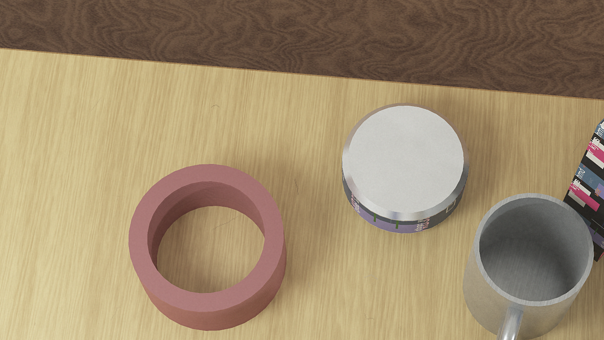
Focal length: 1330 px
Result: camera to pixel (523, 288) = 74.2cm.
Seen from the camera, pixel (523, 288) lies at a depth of 74.2cm.
